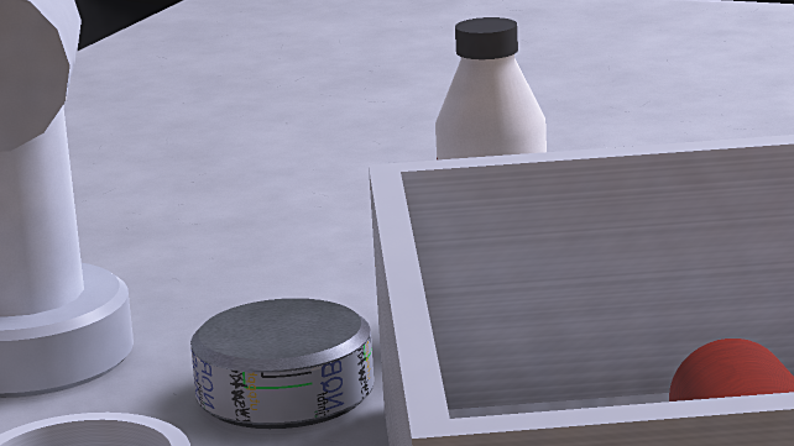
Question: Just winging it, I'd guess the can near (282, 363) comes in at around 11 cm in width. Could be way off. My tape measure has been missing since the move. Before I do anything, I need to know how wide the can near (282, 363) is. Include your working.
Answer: Distance ≈ 107.3 cm
Edge pixels: (193, 371), (371, 355)
Size in the image = √((371 − 193)² + (371 − 355)²) = 179 px
Focal length ≈ 2300 px
Real size = distance × size in the image / focal length = 107.3 × 179 / 2300 = 8.4 cm
